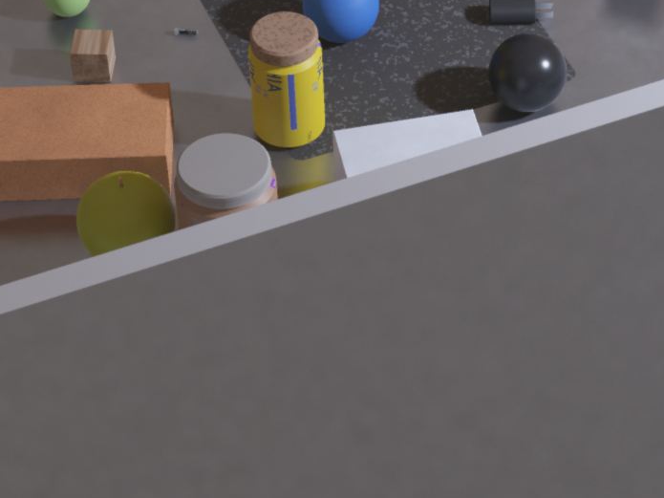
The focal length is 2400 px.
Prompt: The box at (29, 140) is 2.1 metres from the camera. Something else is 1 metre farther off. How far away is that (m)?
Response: 3.1 metres

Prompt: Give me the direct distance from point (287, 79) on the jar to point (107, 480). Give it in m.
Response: 0.67 metres

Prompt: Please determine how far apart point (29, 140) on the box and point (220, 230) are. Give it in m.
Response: 0.73 metres

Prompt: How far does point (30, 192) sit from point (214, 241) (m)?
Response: 0.74 metres

